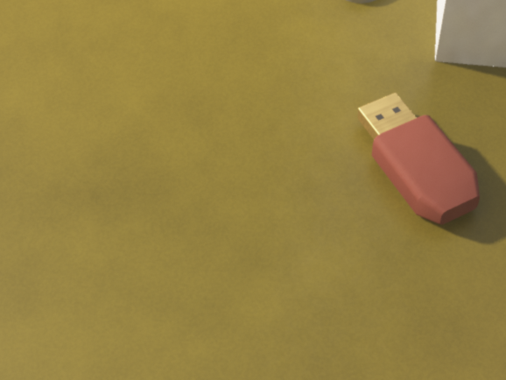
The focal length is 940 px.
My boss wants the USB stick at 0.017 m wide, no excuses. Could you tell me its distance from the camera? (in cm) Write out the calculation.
Physical size: about 1.8 cm
Edges: (390, 178), (446, 136)
Size in the image = sqrt((446 - 390)^2 + (178 - 136)^2) = 70 px
Distance = focal length * physical size / size in the image = 940 * 1.8 / 70 = 24.2 cm
